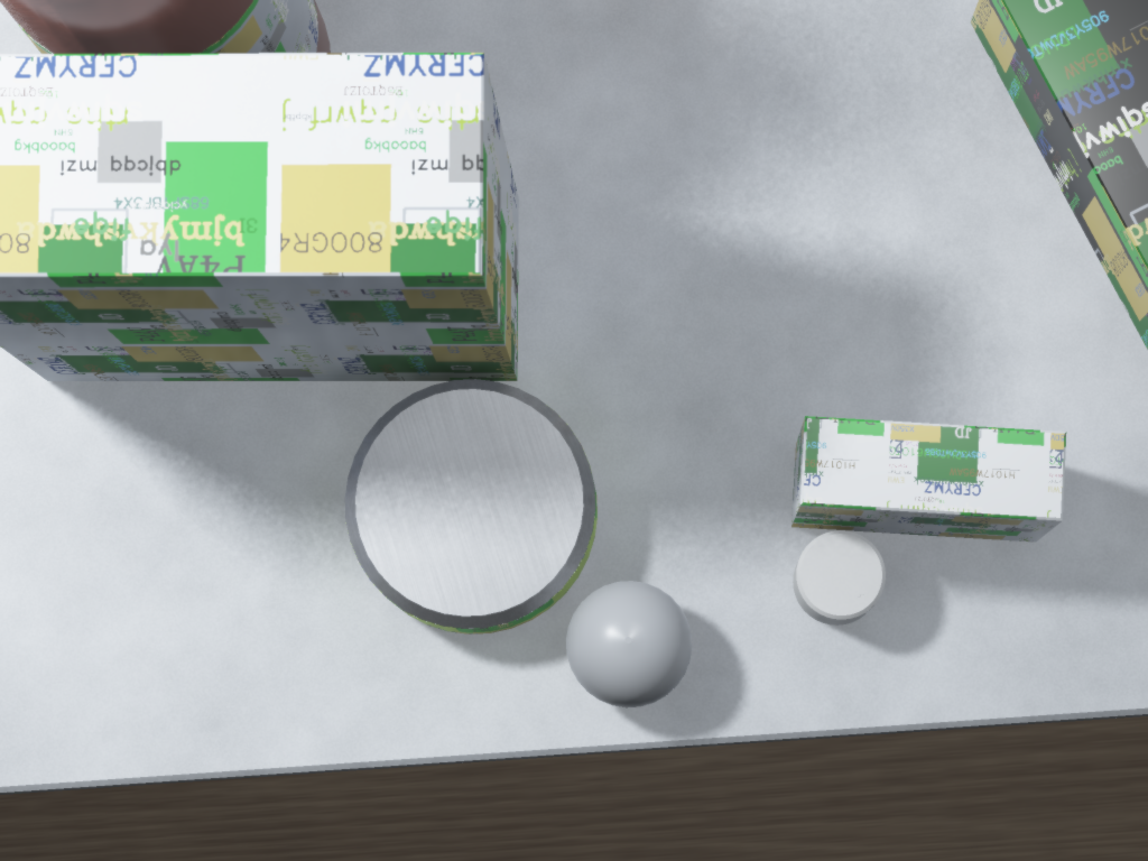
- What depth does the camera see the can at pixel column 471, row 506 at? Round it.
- The can at pixel column 471, row 506 is at a depth of 99 centimeters.
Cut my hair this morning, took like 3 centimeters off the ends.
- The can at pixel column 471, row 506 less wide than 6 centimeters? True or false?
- False
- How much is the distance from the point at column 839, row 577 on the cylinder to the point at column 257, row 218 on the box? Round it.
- A string stretched from the point at column 839, row 577 on the cylinder to the point at column 257, row 218 on the box would measure 26 centimeters.
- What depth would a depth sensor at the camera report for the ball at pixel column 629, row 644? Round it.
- The camera sees the ball at pixel column 629, row 644 at a depth of 98 centimeters.
